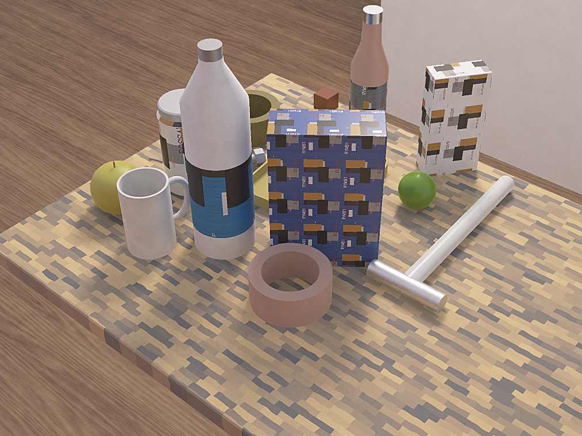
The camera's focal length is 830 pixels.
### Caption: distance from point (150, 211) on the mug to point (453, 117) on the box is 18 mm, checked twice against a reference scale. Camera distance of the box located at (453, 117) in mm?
Roughly 1245 mm

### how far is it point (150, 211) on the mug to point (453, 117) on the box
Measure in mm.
That 18 mm doesn't fit this picture. I'd estimate 471 mm.

